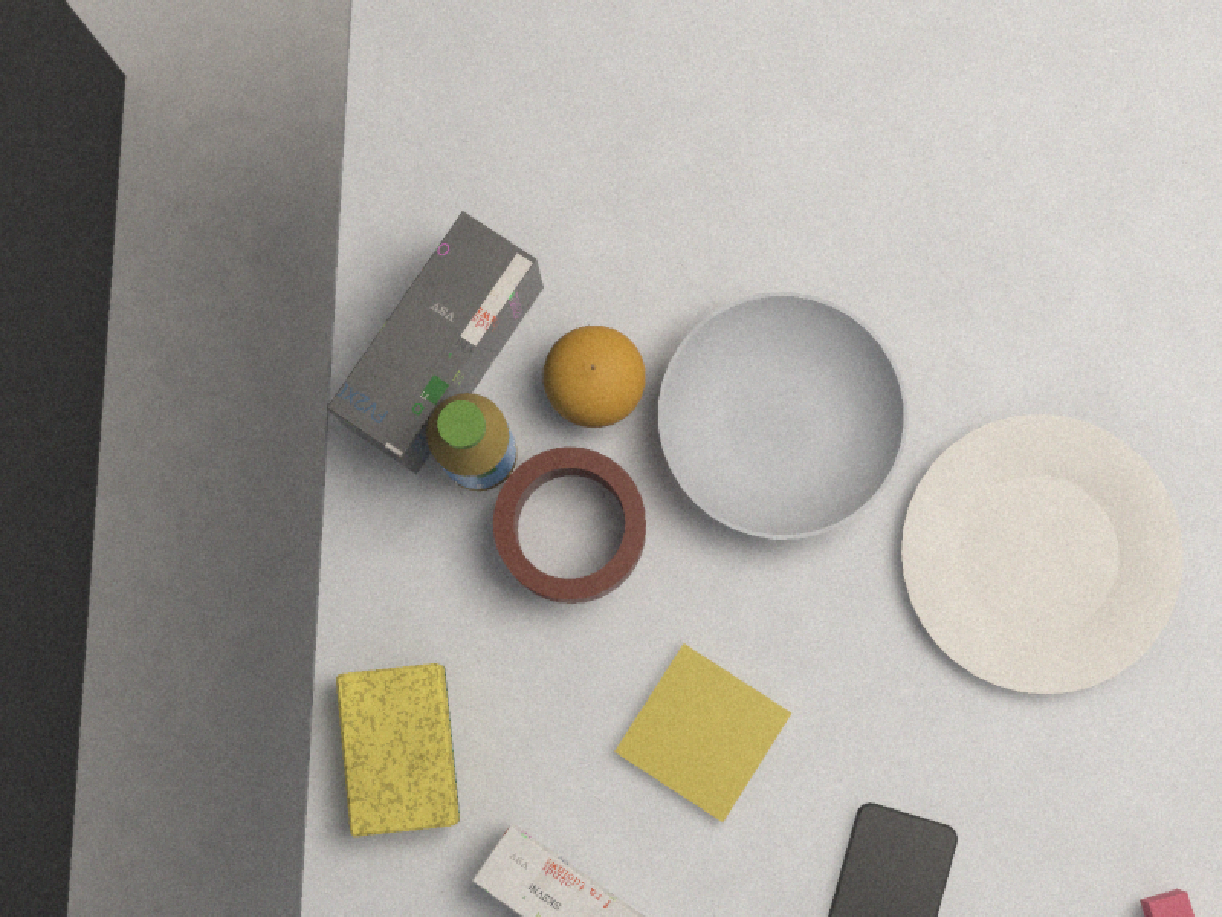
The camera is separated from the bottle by 1.34 m.
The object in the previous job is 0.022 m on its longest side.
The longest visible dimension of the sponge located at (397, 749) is 0.11 m.
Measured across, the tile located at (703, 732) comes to 0.09 m.
